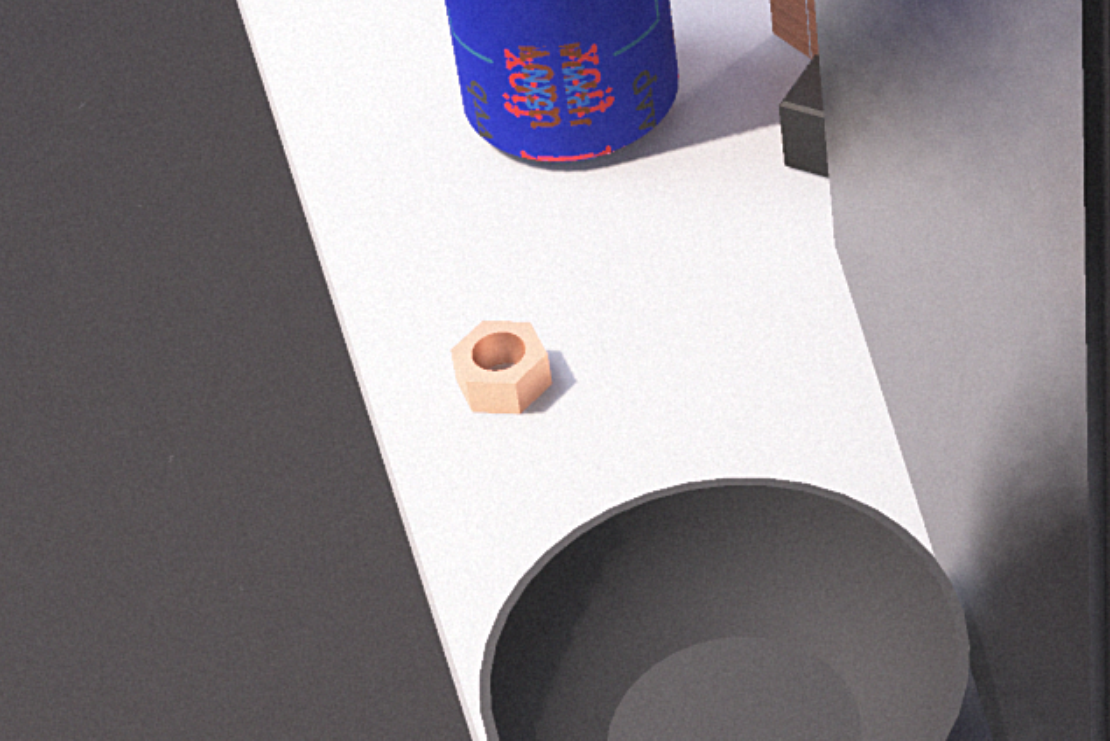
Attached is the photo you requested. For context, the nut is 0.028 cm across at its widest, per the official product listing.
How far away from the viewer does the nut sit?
0.986 metres
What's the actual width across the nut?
It looks closer to 0.028 metres, so I'd double-check that 0.028 cm.
